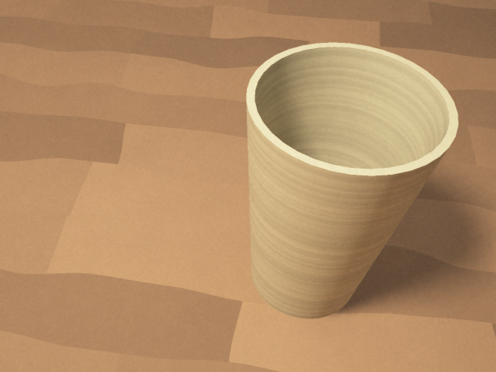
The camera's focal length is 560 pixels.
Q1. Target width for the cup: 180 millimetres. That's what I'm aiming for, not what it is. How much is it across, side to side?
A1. 69 millimetres

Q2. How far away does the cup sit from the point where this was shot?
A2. 189 millimetres

